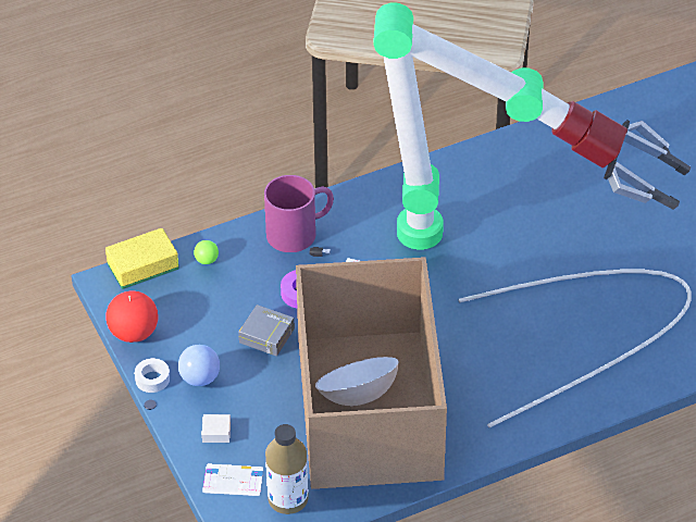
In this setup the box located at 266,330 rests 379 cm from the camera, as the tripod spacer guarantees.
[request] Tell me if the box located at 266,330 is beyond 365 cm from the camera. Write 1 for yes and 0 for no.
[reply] 1
